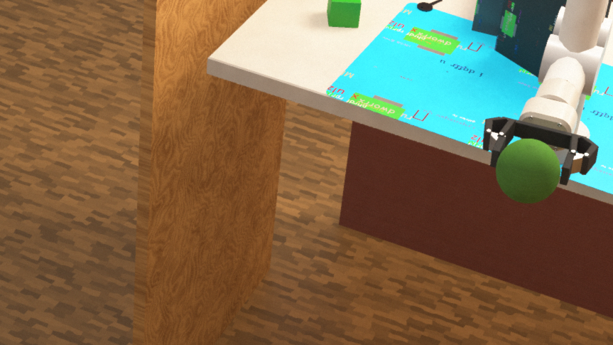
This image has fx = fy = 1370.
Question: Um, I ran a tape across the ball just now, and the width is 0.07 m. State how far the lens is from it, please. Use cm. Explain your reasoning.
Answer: Real size = 7.0 cm (your figure)
Endpoints: (496, 171), (560, 171)
Apparent size = 560 - 496 = 64 px
Depth = focal length · real size / apparent size = 1370 · 7.0 / 64 = 149.8 cm
